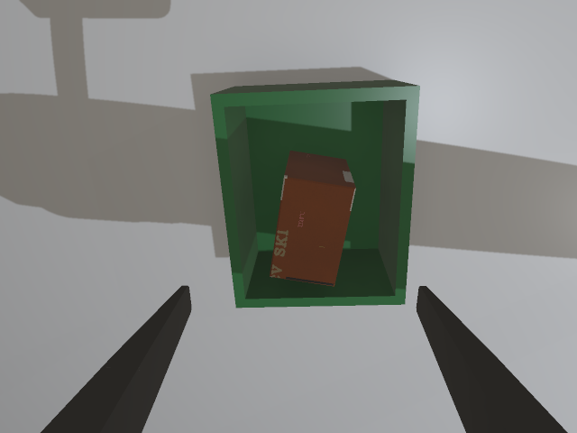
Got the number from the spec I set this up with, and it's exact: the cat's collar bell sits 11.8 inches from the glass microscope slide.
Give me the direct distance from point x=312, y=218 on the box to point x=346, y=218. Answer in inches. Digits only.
0.8
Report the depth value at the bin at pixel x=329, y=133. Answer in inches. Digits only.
10.8
